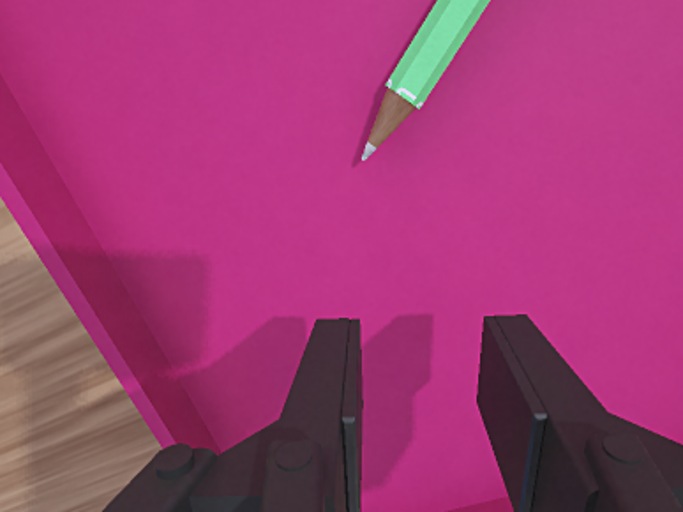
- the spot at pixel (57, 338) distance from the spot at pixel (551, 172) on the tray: 15 cm.
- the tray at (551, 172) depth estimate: 11 cm.
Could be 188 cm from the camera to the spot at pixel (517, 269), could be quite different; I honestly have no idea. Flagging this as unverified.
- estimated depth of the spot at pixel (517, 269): 12 cm.
